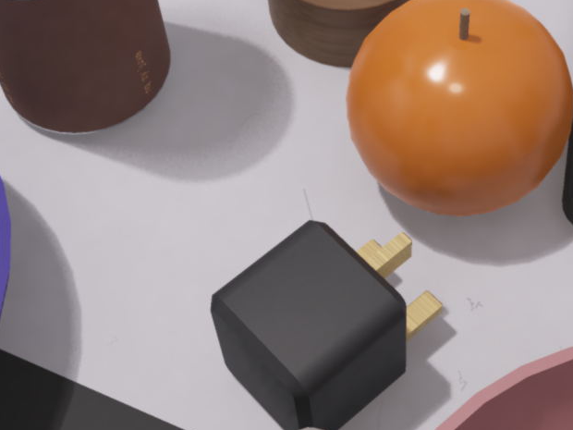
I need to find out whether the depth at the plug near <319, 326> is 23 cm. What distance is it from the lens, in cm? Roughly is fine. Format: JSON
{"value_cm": 31}

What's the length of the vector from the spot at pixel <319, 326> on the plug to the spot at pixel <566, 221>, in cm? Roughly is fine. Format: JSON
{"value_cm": 10}

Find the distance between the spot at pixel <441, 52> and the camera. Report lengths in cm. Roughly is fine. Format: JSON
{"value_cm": 33}

